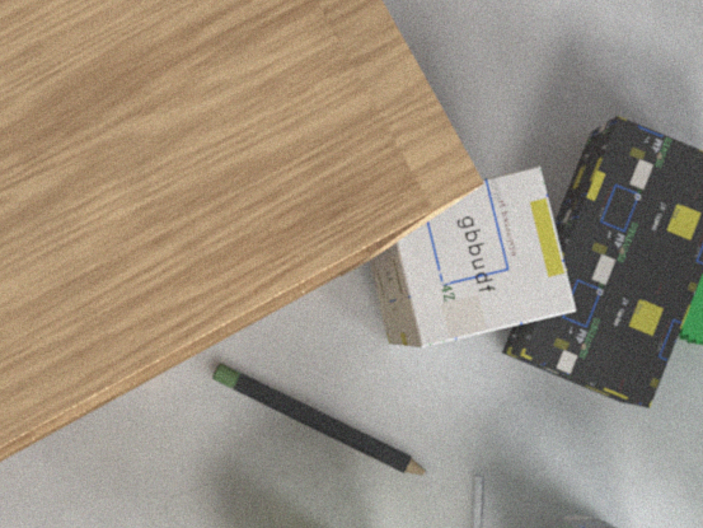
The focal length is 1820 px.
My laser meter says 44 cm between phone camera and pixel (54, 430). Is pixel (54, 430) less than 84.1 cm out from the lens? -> yes
